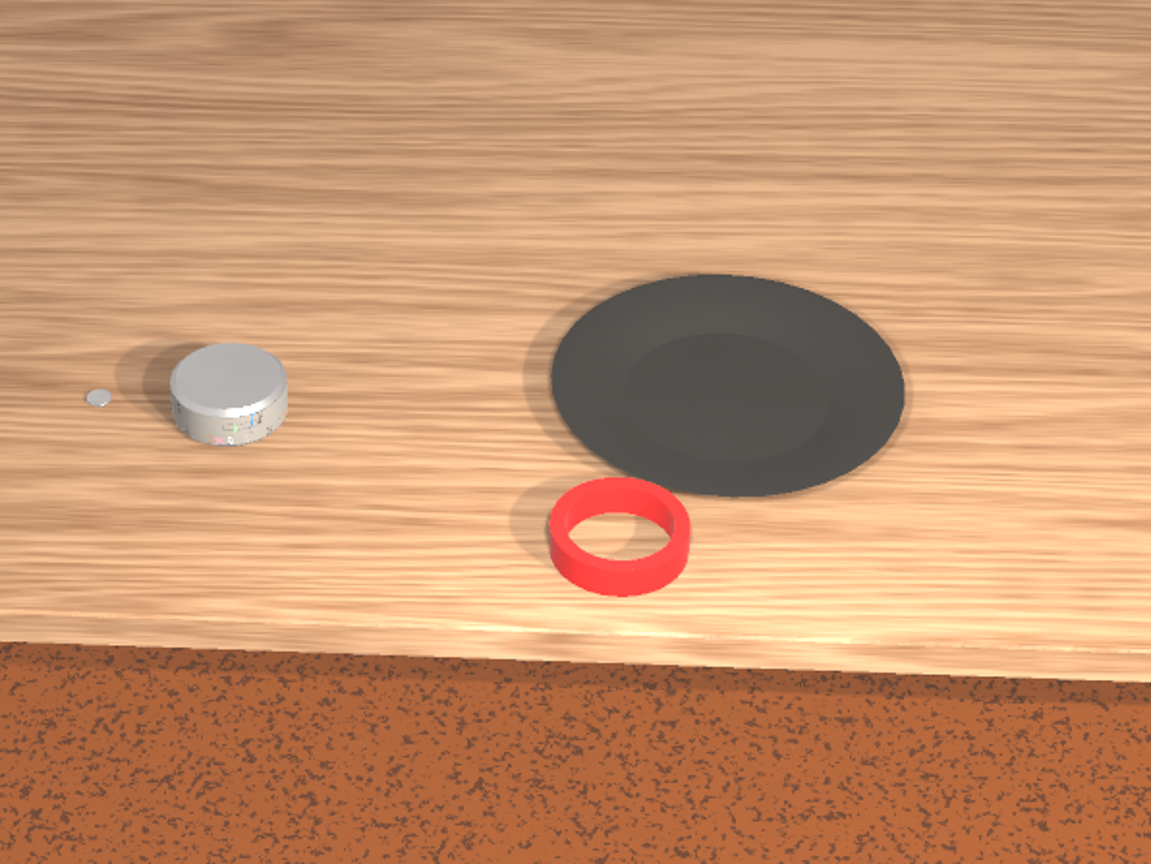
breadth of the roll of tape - 9 cm
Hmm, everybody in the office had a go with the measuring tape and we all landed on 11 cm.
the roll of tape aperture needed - 11 cm
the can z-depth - 265 cm
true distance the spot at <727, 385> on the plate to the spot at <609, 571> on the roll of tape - 28 cm
